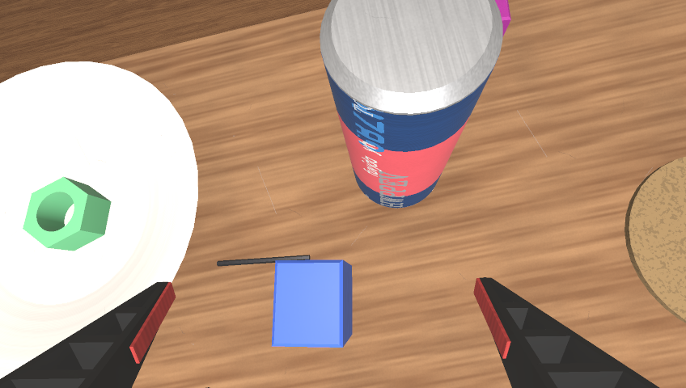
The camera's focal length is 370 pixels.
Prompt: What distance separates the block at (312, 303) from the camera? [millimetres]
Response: 168mm

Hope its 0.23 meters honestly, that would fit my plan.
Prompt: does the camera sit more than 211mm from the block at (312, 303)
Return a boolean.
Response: false

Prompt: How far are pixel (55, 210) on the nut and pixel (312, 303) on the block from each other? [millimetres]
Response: 191mm

